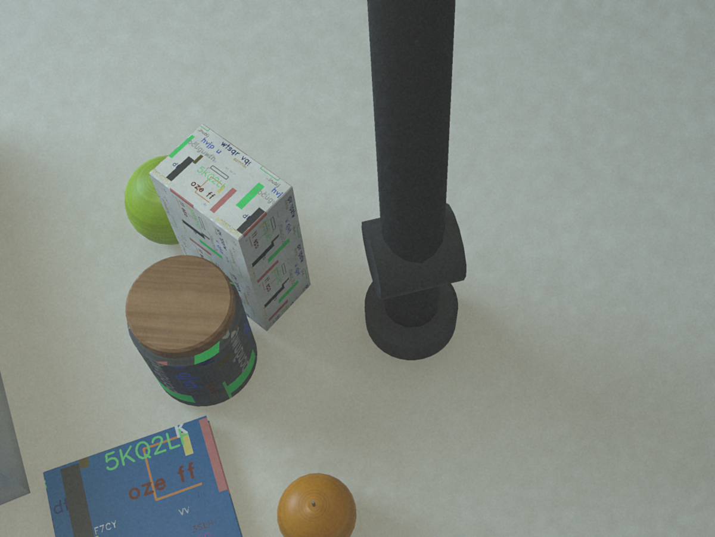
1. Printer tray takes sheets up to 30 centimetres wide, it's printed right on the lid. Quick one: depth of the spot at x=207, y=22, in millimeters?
Around 946 mm
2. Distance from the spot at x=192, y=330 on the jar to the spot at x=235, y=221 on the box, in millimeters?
Around 85 mm
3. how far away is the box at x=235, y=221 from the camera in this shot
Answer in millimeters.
Around 644 mm
